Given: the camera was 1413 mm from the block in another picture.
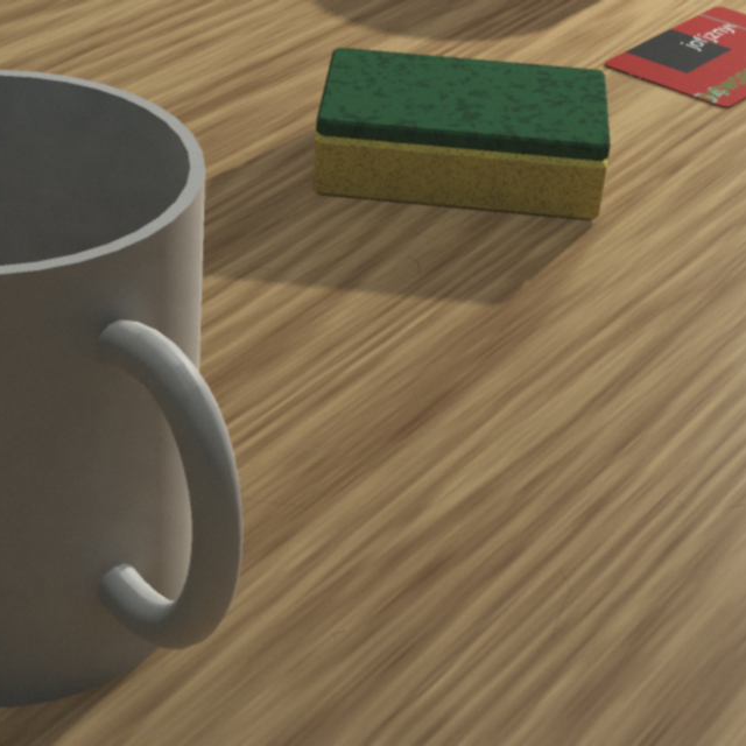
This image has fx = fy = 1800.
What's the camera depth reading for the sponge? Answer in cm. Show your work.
Actual size ≈ 9.2 cm
Edges: (317, 120), (610, 146)
Apparent size = √((610 − 317)² + (146 − 120)²) = 294 px
Depth = focal length × actual size / apparent size = 1800 × 9.2 / 294 = 56.3 cm
